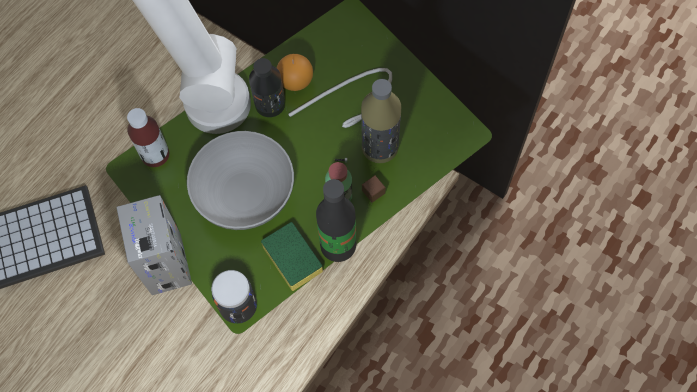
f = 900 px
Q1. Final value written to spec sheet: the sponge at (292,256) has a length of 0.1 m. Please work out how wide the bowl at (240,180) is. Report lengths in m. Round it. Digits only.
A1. 0.2

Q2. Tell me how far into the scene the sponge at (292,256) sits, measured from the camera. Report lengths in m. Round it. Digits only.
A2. 1.5

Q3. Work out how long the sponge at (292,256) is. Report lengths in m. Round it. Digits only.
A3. 0.1

